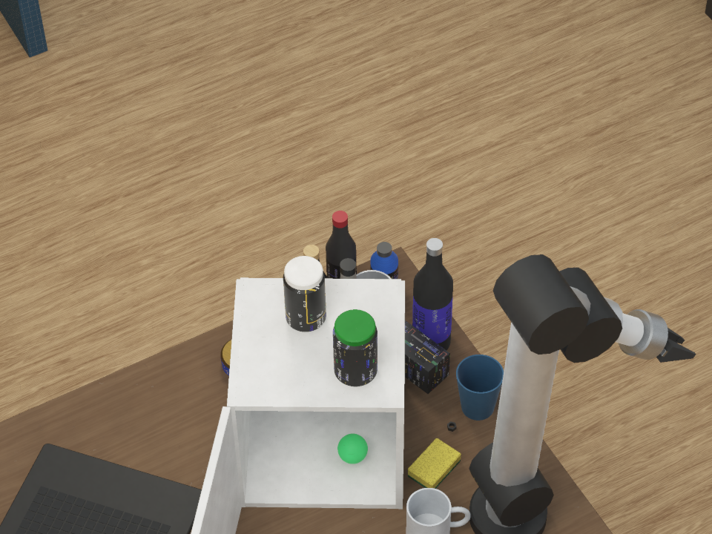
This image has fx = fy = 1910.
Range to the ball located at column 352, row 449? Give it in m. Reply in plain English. 3.55m.
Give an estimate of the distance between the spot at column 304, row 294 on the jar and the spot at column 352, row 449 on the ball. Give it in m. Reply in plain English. Straight line: 0.39m.
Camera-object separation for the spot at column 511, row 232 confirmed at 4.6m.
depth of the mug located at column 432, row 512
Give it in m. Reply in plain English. Depth: 3.33m.
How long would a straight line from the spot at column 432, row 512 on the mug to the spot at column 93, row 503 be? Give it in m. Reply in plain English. I get 0.59m.
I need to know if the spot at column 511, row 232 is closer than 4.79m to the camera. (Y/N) Y.
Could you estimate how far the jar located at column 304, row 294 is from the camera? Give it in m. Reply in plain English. The camera is 3.11m from the jar located at column 304, row 294.
